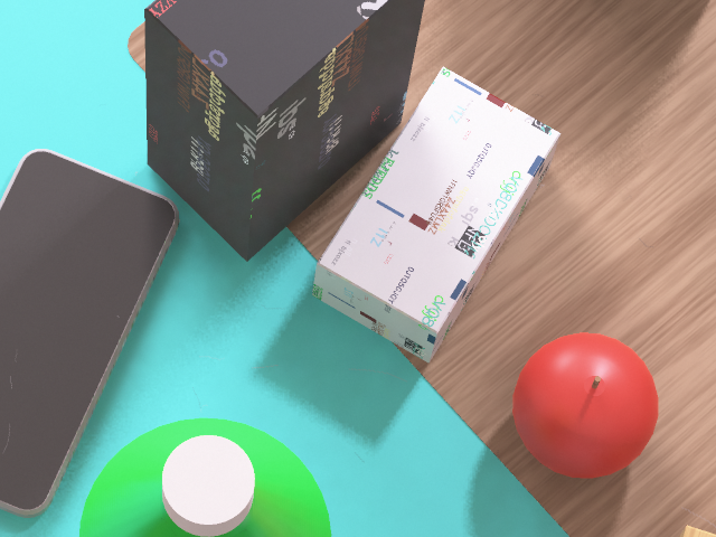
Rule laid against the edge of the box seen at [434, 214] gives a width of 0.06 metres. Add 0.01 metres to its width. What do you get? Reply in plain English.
That comes to 0.07 metres.
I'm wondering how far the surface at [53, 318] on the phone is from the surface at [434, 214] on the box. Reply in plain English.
Straight line: 0.16 metres.
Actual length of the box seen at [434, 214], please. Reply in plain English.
0.11 metres end to end.
